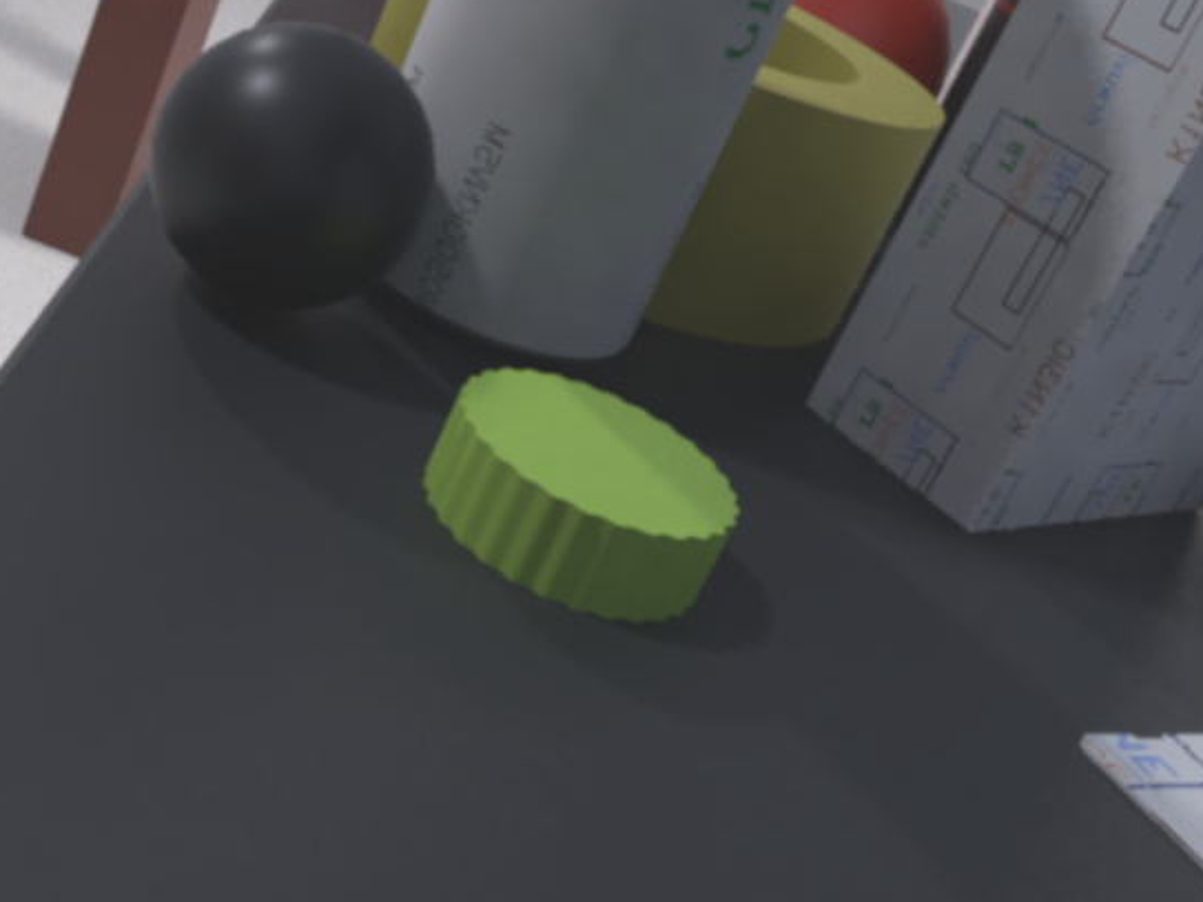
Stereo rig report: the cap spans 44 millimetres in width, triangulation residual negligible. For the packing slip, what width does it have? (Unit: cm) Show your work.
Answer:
Real size ≈ 4.4 cm (your figure)
There's nothing to calculate: the width is 4.4 cm.
